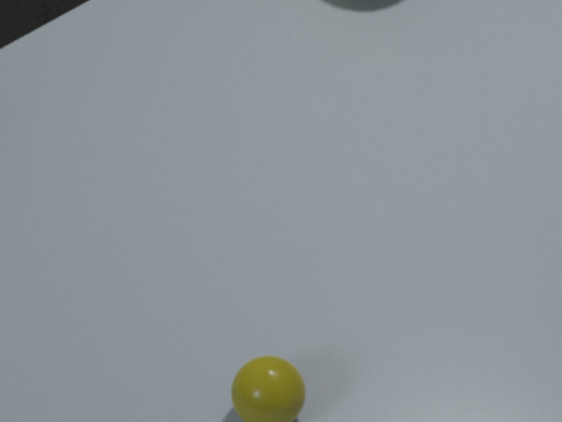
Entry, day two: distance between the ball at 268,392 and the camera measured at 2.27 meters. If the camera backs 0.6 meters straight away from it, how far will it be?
2.87 meters

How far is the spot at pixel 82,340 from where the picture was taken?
around 2.36 meters

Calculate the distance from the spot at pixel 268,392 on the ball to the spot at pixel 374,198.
around 0.24 meters

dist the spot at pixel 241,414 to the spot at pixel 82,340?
around 0.15 meters

